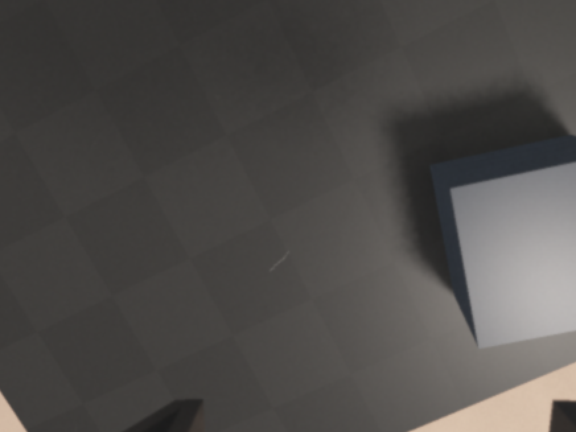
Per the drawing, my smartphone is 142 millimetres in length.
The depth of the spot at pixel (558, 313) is 202 millimetres.
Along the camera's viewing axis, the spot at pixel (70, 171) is 259 millimetres out.
